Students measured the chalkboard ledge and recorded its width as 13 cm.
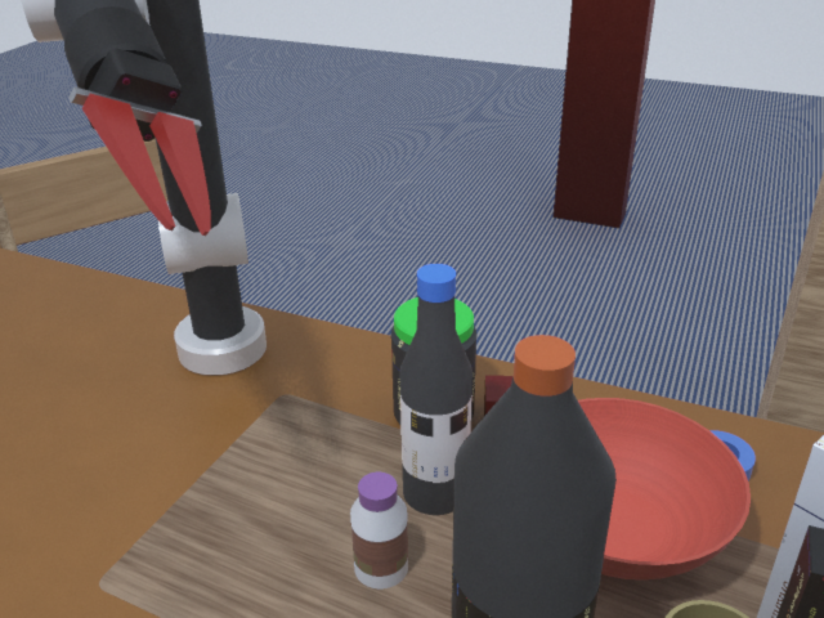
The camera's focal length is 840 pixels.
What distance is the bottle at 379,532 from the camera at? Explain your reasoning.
Real size ≈ 4.3 cm
Endpoints: (352, 530), (407, 530)
Size in pixels = 407 − 352 = 55 px
Distance from the camera = focal length × real size / size in pixels = 840 × 4.3 / 55 = 65.7 cm
